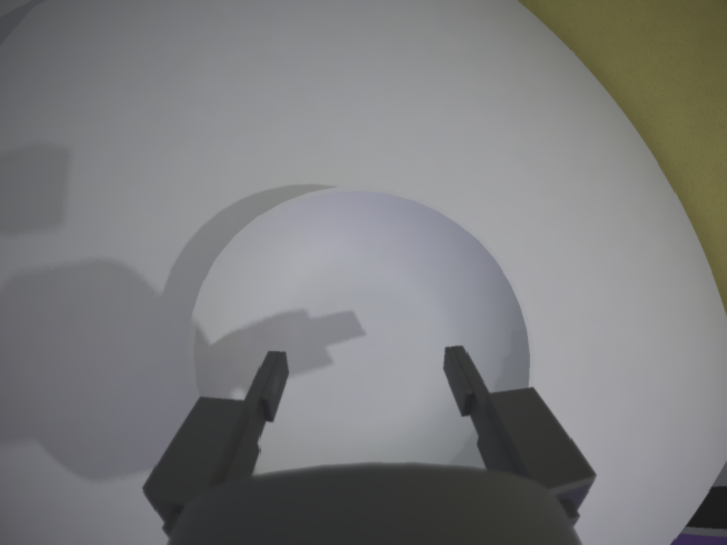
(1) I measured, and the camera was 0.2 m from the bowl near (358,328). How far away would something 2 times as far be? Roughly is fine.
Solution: It works out to 0.4 m.
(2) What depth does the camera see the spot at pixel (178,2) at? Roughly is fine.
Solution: The depth is 0.32 m.
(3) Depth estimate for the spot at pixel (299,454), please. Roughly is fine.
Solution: The camera is 0.16 m from the spot at pixel (299,454).
